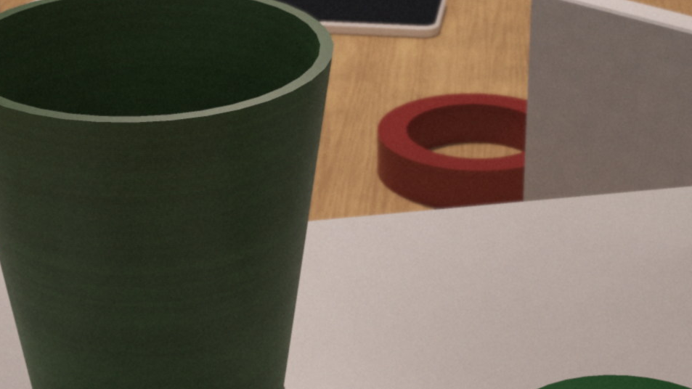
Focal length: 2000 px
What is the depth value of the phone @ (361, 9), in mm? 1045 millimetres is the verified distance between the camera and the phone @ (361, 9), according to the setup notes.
1045 millimetres.
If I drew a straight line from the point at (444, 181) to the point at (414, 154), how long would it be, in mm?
19 millimetres.
